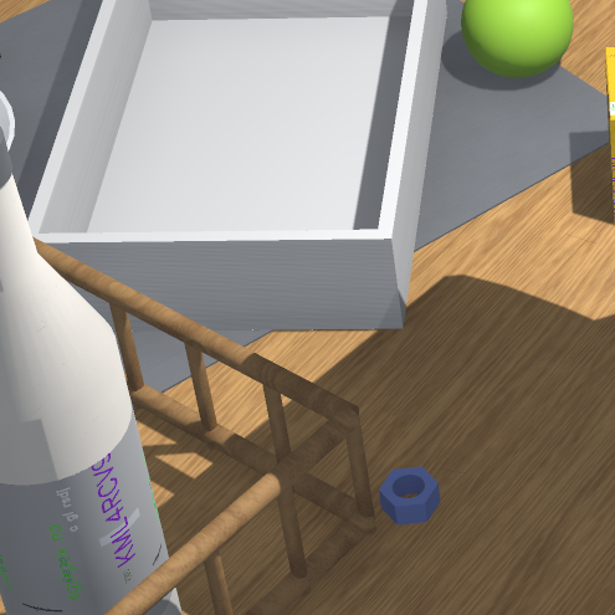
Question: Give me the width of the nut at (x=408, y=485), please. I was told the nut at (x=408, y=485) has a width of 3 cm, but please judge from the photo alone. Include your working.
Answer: Distance ≈ 113.2 cm
Endpoints: (381, 498), (439, 492)
Apparent size = √((439 − 381)² + (498 − 492)²) = 58 px
Focal length ≈ 2290 px
True size = distance × apparent size / focal length = 113.2 × 58 / 2290 = 2.9 cm
